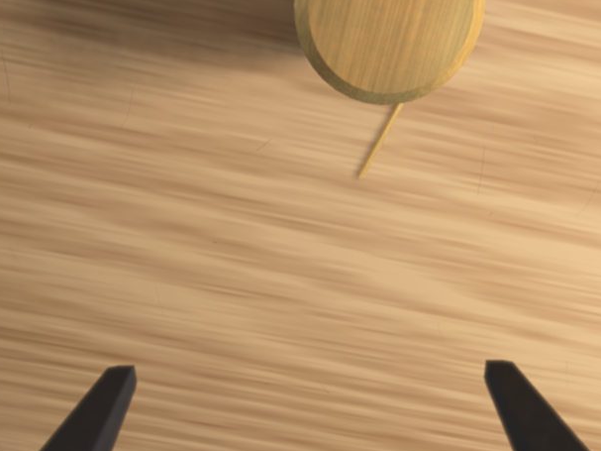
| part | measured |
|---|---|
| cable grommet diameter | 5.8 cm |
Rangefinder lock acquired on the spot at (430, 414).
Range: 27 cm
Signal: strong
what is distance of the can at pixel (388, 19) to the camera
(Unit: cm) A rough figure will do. 12 cm
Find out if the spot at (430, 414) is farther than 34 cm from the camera no
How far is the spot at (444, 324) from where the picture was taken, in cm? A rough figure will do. 25 cm
